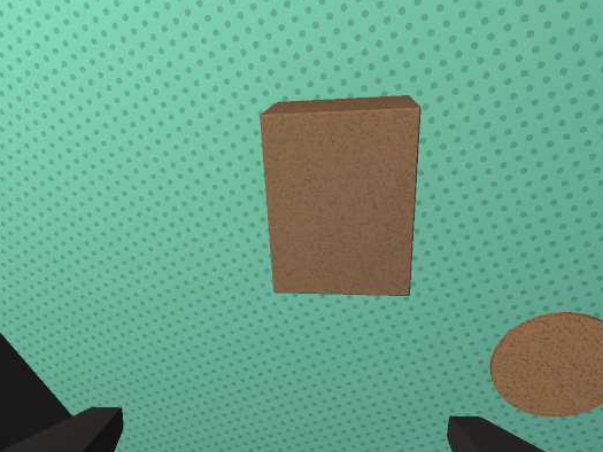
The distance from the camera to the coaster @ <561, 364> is 30.8 cm.
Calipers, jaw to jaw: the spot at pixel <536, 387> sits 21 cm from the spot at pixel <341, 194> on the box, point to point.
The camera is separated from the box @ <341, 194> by 22.7 cm.
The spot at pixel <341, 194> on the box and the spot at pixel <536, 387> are 21 cm apart.
